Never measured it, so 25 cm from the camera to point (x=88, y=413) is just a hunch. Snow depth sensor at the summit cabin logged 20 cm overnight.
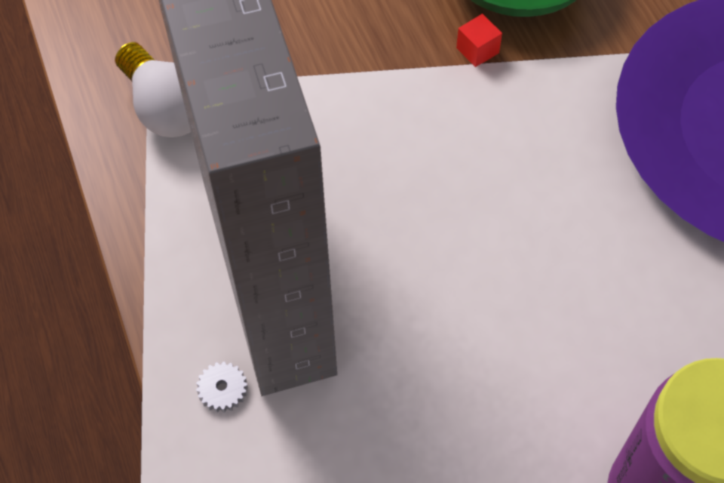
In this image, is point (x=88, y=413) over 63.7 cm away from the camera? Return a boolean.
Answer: True
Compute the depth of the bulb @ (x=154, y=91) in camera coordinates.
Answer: 85.9 cm.
